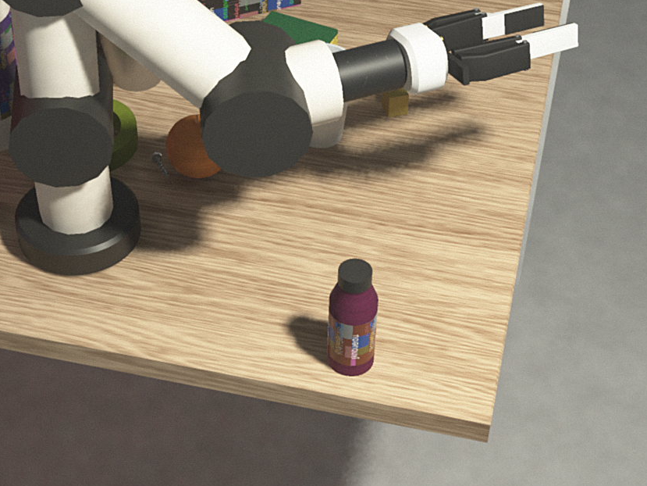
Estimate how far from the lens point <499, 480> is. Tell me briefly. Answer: 2.04 m, roughly.
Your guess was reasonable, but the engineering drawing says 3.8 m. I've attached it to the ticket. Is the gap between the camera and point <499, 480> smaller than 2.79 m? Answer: No.
